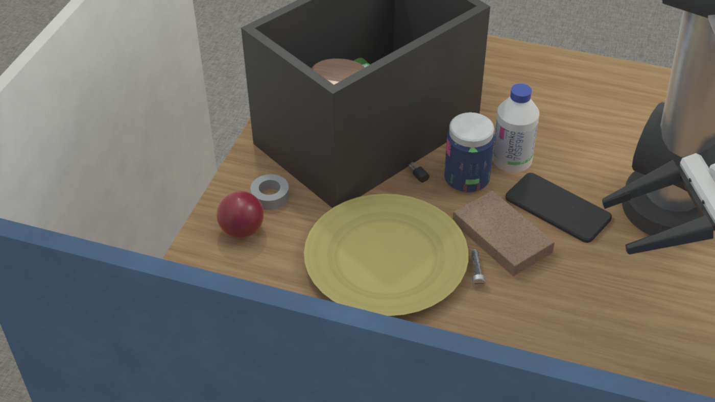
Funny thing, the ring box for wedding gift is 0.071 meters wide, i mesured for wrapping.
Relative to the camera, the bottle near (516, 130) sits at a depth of 1.49 meters.
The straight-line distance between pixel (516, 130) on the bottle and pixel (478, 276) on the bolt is 0.24 meters.
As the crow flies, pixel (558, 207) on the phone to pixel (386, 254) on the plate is 0.27 meters.
